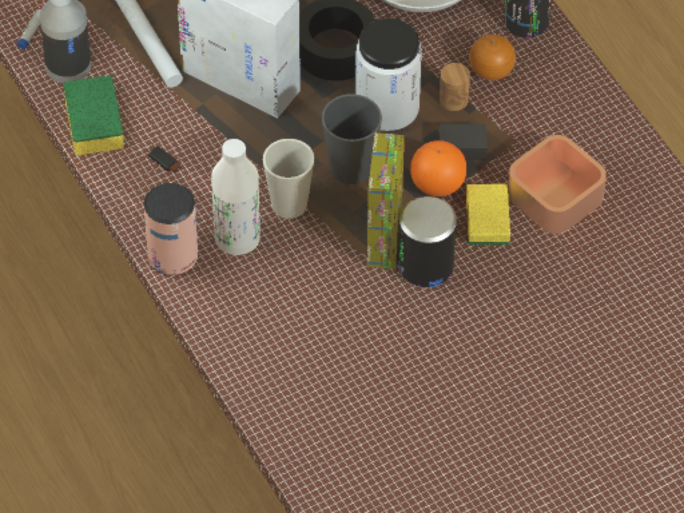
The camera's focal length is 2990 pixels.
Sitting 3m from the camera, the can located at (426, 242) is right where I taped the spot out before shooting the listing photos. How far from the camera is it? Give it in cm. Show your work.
Distance = 300.0 cm (as stated)
No estimate is needed, so the answer is 300.0 cm.
